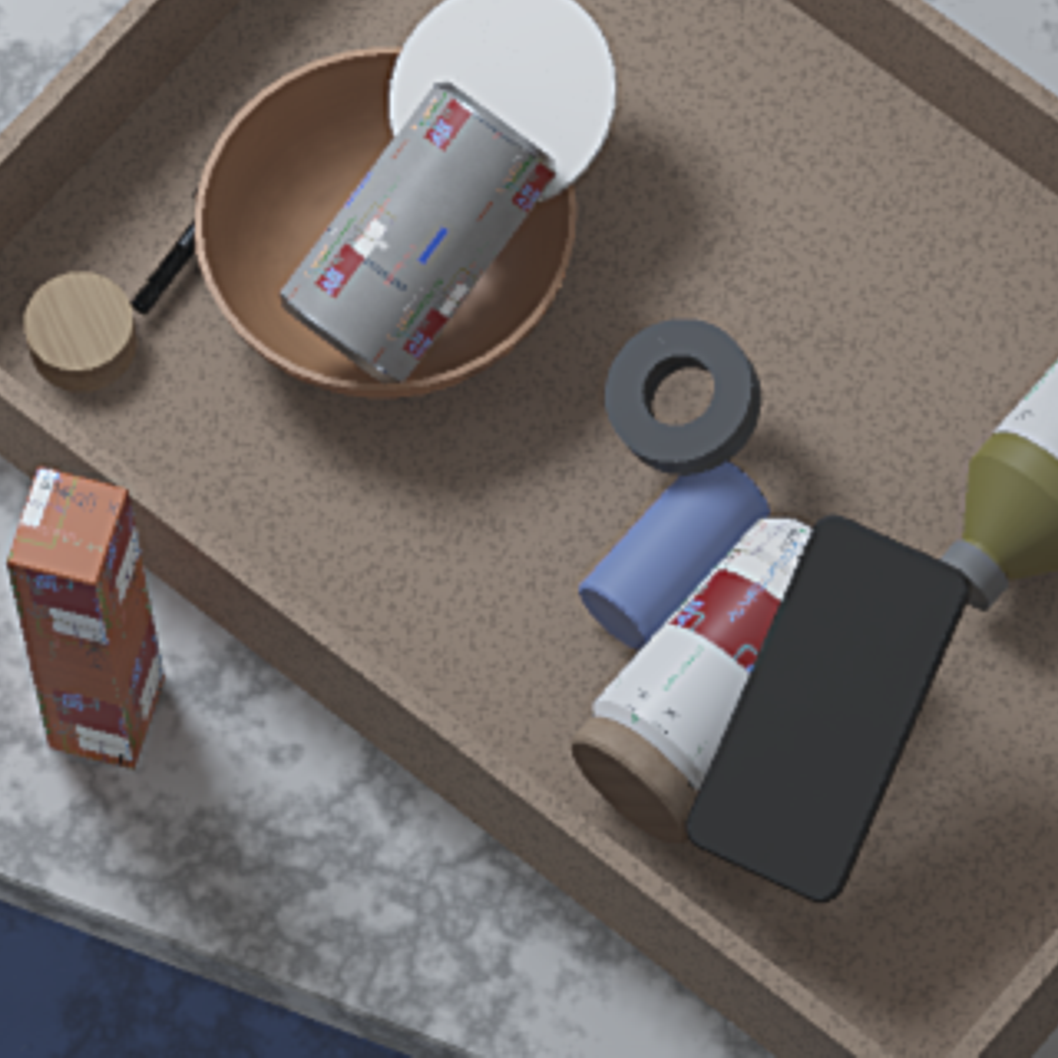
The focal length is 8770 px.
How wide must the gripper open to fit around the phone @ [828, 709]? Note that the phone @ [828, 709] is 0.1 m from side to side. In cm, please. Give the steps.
Real size = 10.0 cm (given)
Answer: 10.0 cm
